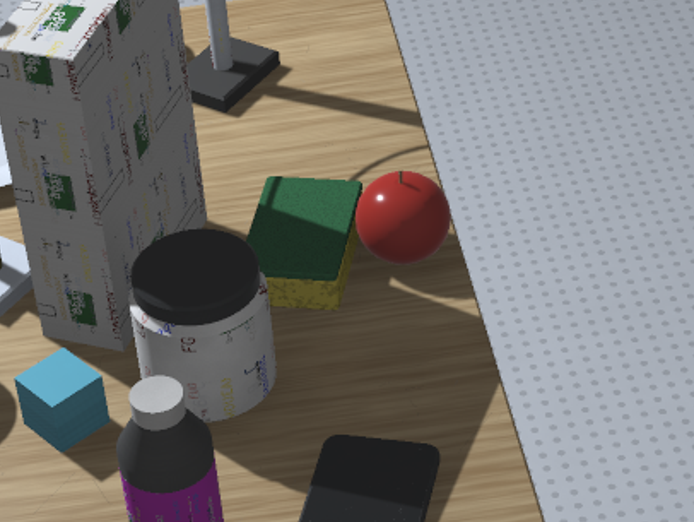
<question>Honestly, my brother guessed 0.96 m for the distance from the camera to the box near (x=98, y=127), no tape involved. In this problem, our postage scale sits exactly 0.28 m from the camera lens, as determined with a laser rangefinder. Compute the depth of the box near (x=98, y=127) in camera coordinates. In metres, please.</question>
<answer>1.29 m</answer>
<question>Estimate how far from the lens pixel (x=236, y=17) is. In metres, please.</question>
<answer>1.68 m</answer>
